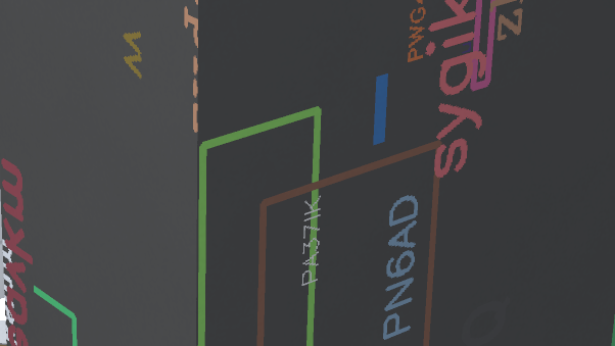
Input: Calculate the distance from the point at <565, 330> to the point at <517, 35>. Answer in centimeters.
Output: 6.5
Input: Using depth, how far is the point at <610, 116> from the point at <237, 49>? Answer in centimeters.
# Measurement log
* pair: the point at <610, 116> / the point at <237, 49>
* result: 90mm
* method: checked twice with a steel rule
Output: 9
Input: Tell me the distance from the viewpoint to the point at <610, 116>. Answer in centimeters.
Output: 34.5
